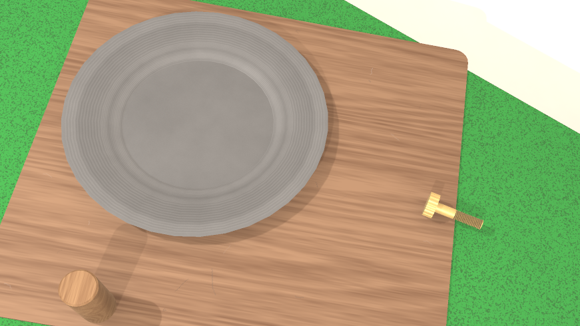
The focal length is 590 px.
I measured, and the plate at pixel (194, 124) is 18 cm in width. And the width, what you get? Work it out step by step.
Physical size ≈ 18.0 cm (as stated)
No estimate is needed, so the answer is 18.0 cm.
